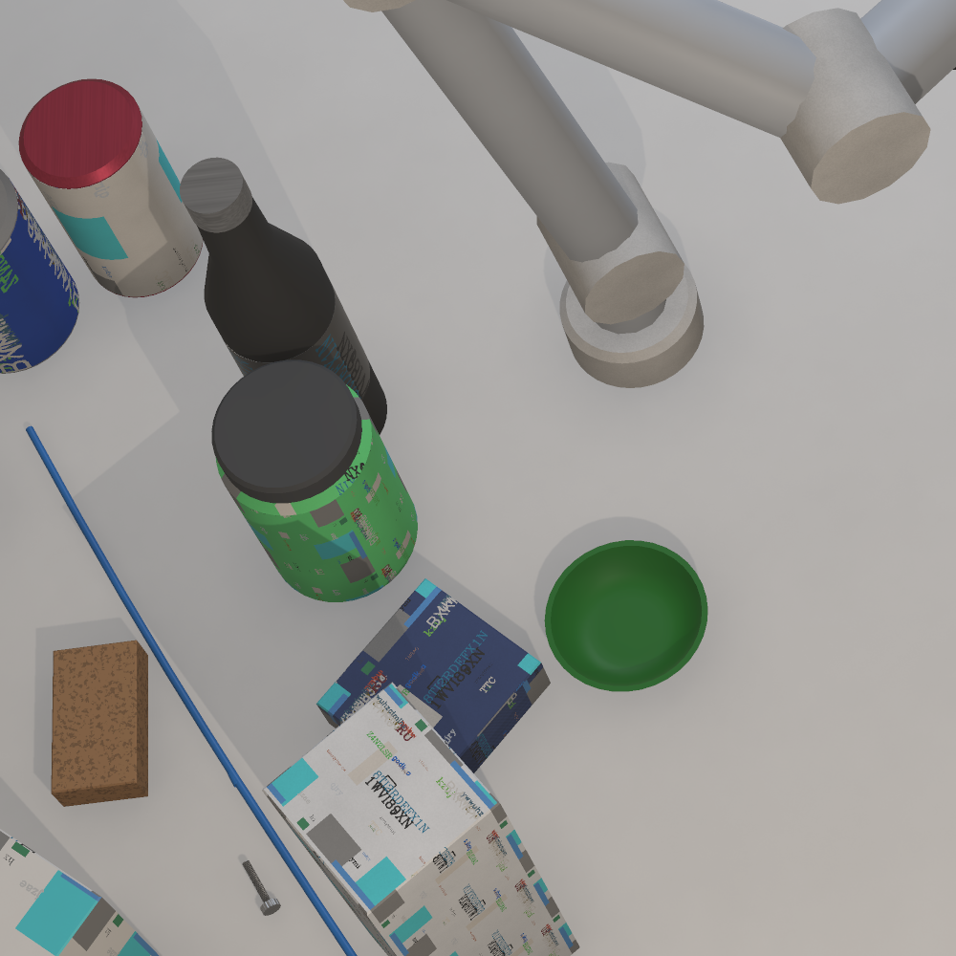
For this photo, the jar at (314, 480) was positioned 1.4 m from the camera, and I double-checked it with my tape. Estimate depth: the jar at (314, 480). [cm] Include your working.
Depth = 140.0 cm, as given
So the depth is 140.0 cm.
